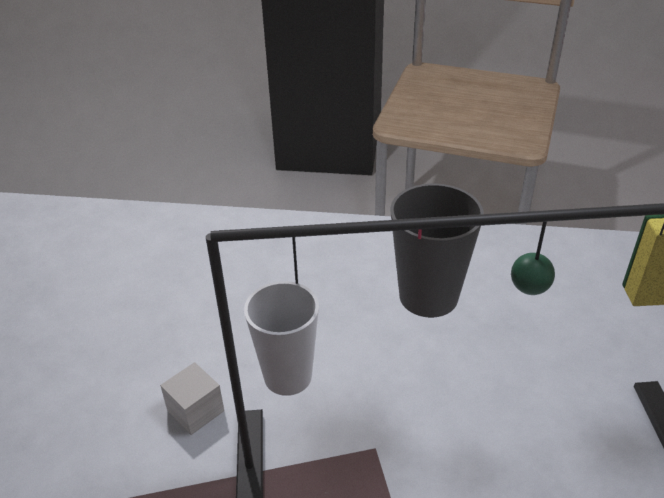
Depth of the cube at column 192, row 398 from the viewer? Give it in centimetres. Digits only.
87.3
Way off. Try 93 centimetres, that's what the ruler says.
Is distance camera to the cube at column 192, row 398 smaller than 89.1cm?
no
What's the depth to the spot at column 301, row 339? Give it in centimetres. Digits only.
66.8
